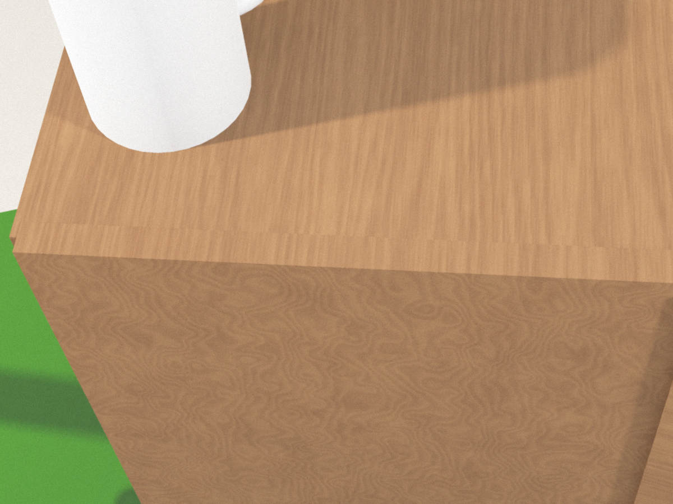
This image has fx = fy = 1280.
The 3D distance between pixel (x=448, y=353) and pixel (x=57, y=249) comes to 6.9 in.
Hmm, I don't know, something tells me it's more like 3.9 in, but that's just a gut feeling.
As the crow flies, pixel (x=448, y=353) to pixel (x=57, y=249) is 6.9 in.
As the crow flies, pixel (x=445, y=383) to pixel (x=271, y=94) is 6.1 in.
